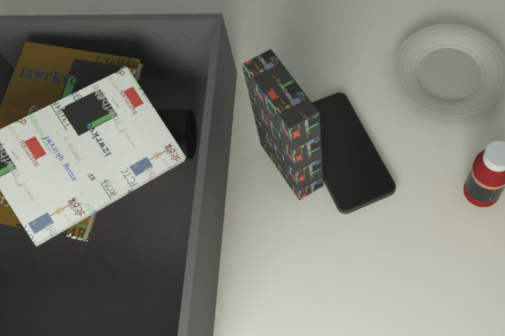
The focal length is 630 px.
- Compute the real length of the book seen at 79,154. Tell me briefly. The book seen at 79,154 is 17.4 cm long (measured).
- The longest visible dimension of the book seen at 79,154 is 17.4 cm.
